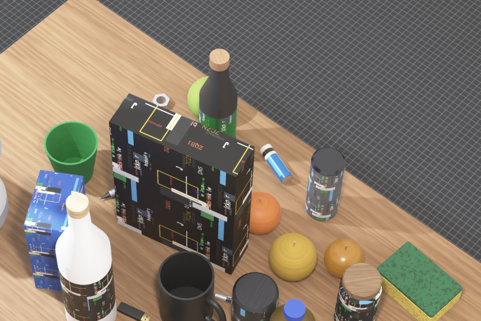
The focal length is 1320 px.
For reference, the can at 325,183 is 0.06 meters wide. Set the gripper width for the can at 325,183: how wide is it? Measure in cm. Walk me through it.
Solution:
True size = 6.0 cm (from the question)
Answer: 6.0 cm
